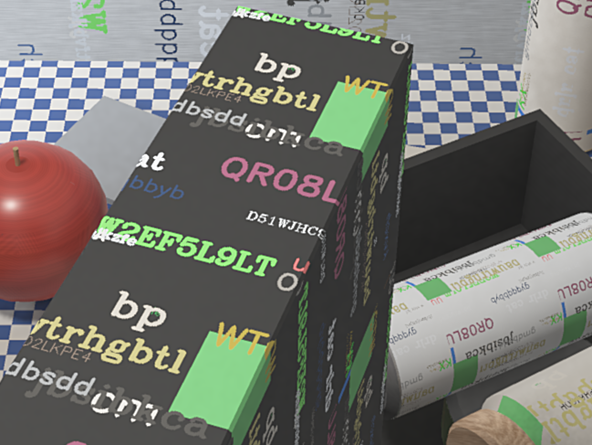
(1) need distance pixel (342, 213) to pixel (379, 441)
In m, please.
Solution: 0.18 metres
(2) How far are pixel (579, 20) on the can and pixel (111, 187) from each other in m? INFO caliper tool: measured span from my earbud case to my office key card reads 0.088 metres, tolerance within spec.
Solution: 0.264 metres
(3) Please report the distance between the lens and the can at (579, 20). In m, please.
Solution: 0.774 metres
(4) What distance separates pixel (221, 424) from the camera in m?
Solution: 0.318 metres
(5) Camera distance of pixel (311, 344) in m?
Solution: 0.377 metres
